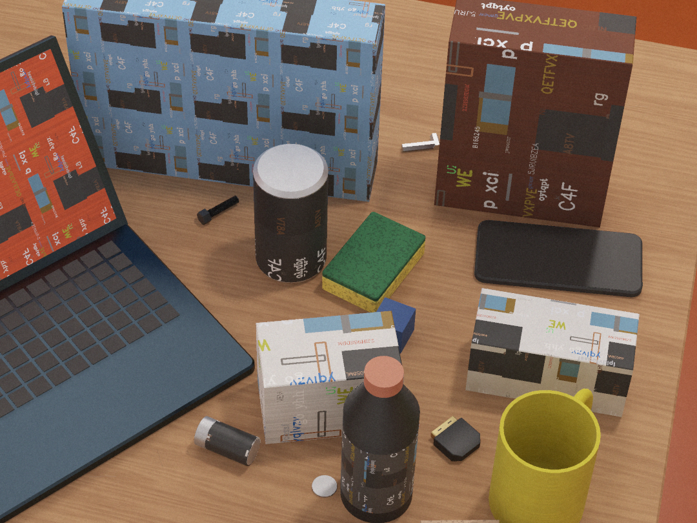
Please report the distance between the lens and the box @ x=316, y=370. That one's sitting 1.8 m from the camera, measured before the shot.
That's 1.8 m.
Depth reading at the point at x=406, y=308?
Depth: 1.94 m.
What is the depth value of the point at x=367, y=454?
1.71 m.
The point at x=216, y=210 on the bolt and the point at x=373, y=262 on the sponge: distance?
I get 0.22 m.
